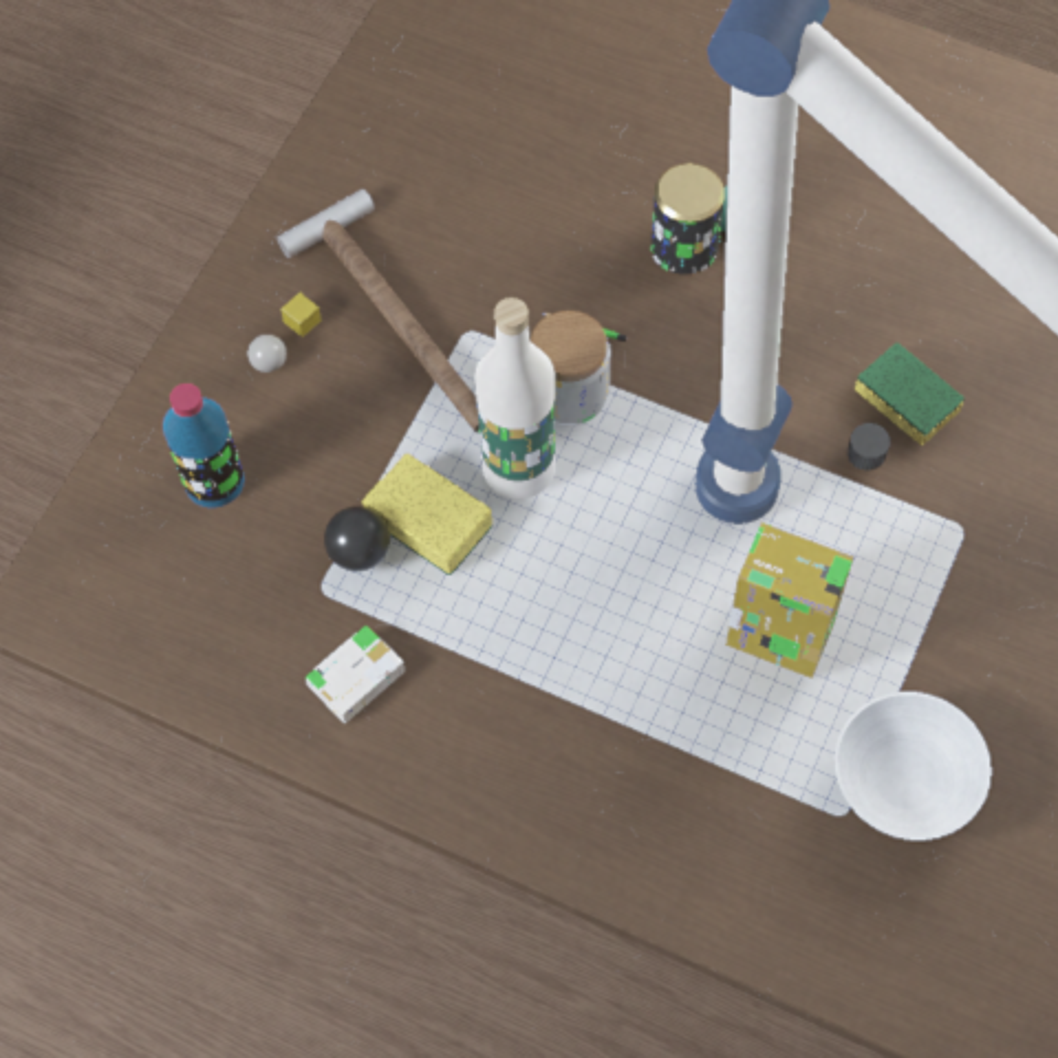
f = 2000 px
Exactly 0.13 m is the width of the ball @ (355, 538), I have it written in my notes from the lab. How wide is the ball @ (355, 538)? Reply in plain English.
0.13 m wide.

